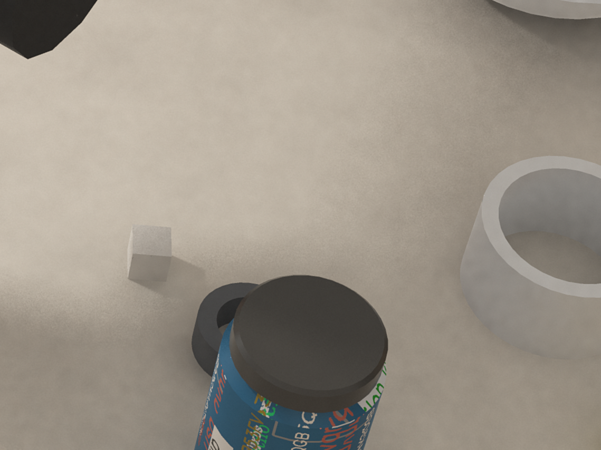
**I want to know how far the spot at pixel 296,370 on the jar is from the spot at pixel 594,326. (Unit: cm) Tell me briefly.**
Approximately 23.5 cm.

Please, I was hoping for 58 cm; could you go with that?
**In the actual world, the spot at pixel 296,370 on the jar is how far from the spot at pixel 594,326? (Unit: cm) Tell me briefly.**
That's roughly 23.5 cm.

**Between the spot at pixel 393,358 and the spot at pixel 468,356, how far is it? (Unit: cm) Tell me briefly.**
Around 3.9 cm.

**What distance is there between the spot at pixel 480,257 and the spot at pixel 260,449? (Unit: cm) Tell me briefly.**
Estimated: 21.4 cm.

